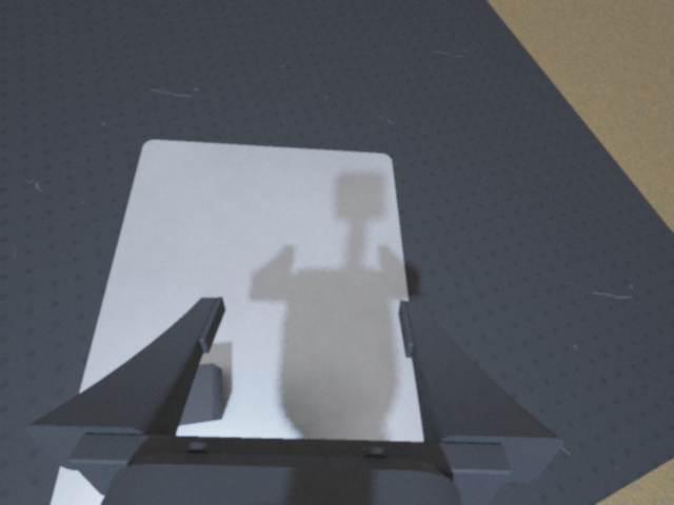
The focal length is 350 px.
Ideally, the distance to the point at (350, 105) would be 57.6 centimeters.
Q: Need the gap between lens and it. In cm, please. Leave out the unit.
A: 34.9
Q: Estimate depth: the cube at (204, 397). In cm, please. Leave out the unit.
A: 19.5
